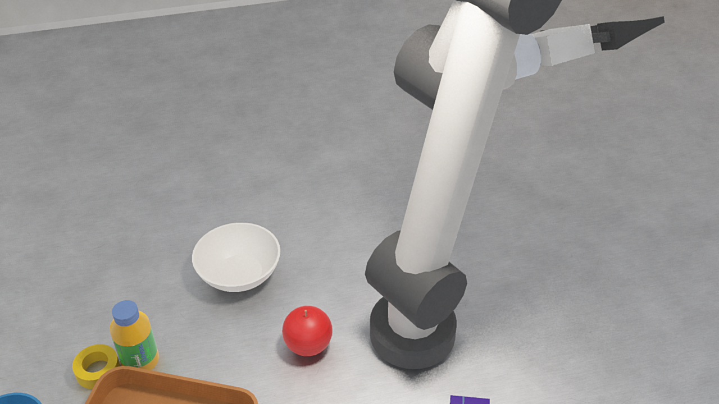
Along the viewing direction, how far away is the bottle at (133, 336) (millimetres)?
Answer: 1004 mm.
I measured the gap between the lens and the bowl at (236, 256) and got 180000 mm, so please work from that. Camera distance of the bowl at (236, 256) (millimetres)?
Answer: 180000 mm can't be right. It looks like about 1192 mm.
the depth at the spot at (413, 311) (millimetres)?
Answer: 968 mm.
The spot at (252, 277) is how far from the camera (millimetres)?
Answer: 1163 mm.
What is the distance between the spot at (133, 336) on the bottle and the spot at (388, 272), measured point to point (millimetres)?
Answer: 317 mm.
